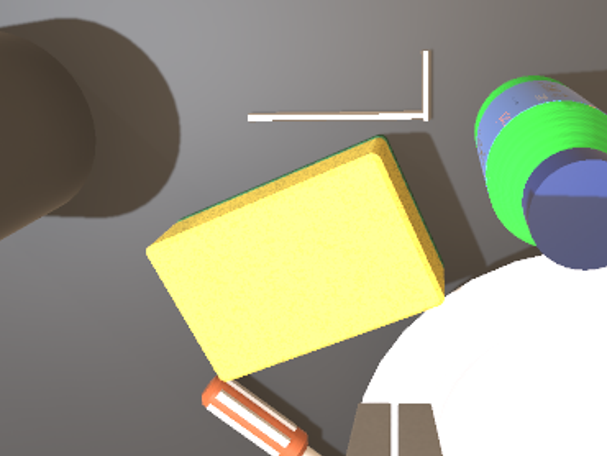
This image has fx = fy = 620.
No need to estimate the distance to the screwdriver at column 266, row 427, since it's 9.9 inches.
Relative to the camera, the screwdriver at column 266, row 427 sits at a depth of 9.9 inches.
